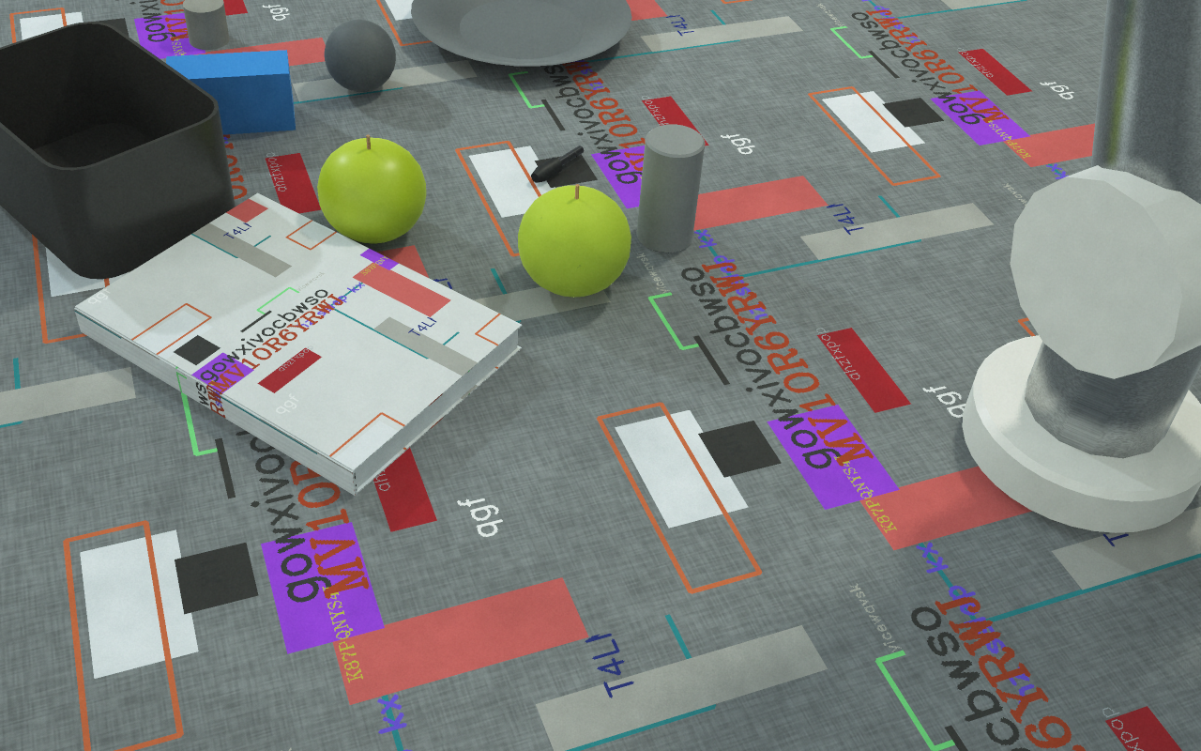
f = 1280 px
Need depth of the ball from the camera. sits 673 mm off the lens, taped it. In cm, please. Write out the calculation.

Distance from the camera = 67.3 cm, as given
There's nothing to calculate: the depth is 67.3 cm.
